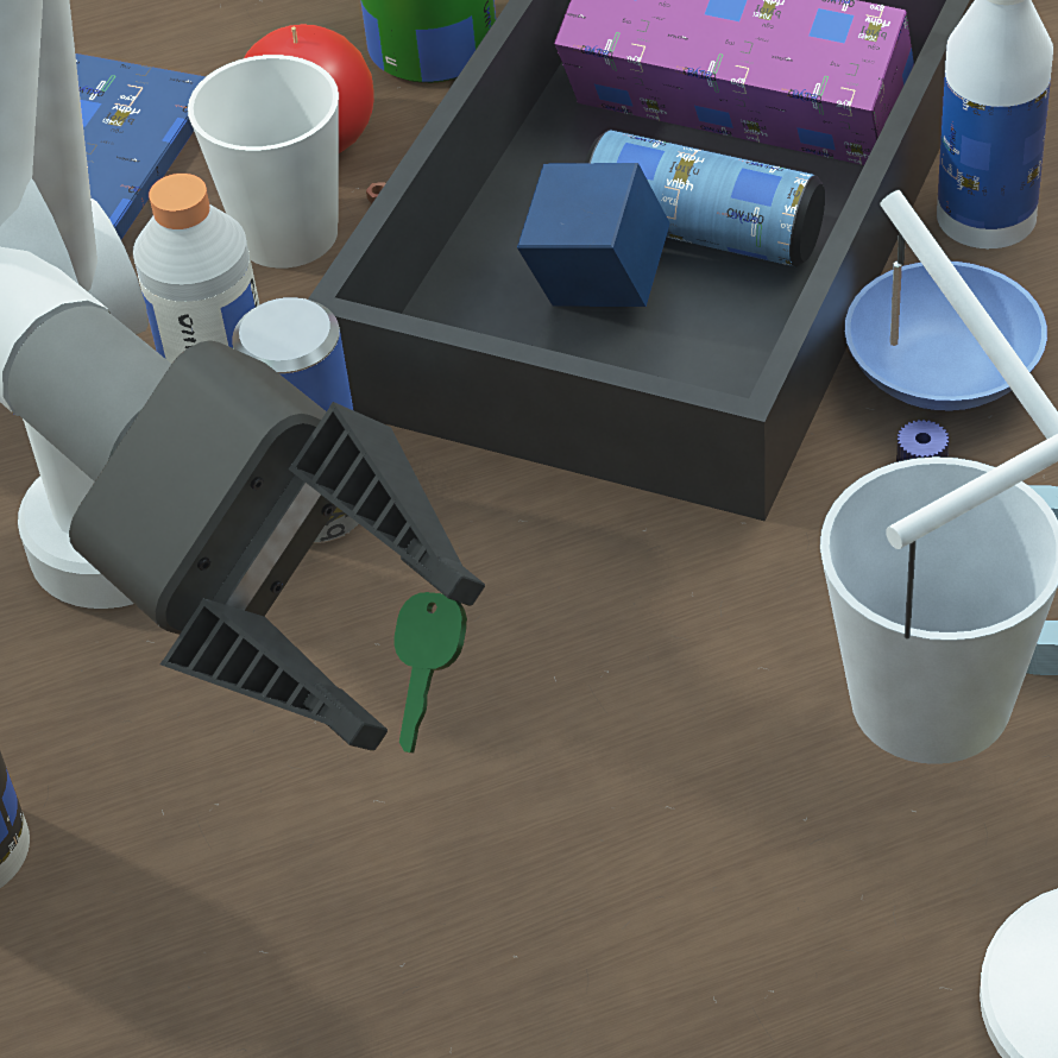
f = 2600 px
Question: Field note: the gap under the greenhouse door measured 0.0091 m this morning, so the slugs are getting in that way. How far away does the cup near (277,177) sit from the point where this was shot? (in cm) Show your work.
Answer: Real size ≈ 7.2 cm
Edges: (207, 161), (337, 161)
Size in the image = 337 - 207 = 130 px
Depth = focal length * real size / size in the image = 2600 * 7.2 / 130 = 144.0 cm
